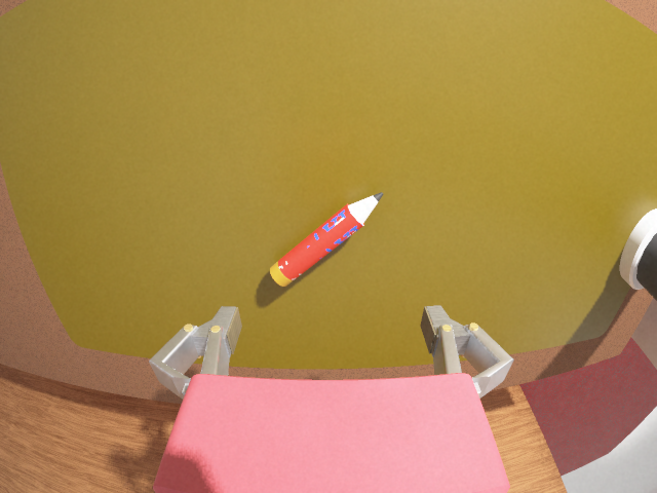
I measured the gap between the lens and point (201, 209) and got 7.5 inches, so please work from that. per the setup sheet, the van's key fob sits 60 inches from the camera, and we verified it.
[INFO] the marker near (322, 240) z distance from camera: 7.3 inches
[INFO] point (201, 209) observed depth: 7.5 inches
